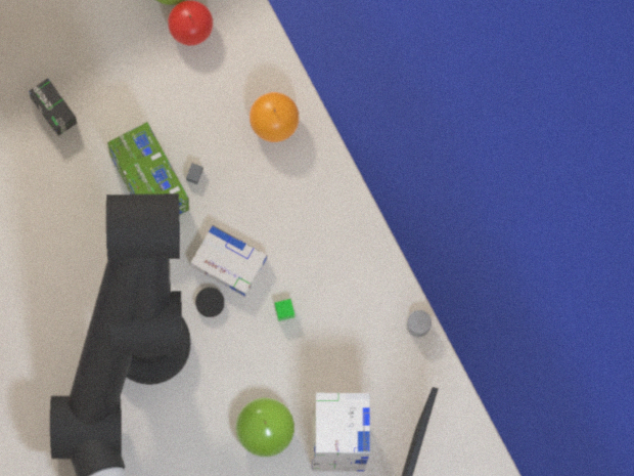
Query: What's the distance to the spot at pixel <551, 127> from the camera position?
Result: Roughly 4.75 metres.
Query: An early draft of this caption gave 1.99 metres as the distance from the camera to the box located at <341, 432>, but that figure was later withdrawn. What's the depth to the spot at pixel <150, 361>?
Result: Looks like 3.99 metres.
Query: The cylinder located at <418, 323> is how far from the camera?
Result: I'd say 4.03 metres.
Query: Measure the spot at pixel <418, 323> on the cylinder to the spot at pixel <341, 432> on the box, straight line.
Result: Roughly 0.26 metres in a straight line.
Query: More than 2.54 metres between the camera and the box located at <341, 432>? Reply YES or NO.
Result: YES
